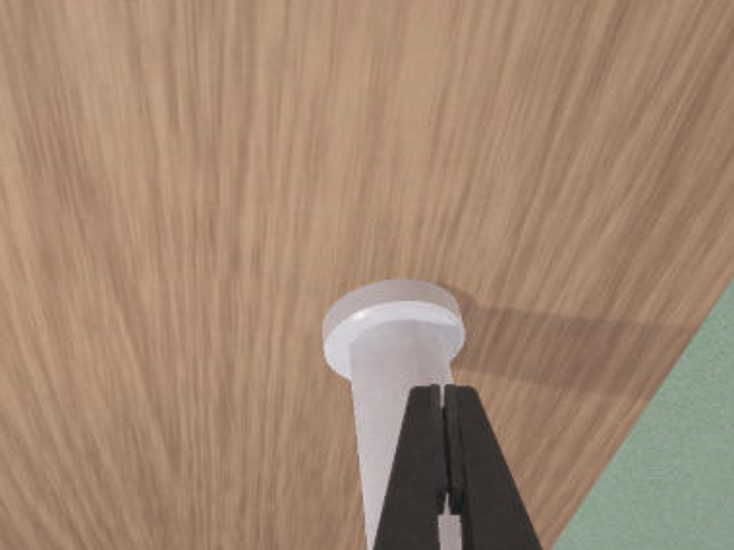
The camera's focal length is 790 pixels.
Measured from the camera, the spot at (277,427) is 24 inches away.
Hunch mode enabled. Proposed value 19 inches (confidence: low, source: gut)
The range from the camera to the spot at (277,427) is 24 inches.
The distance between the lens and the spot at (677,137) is 16 inches.
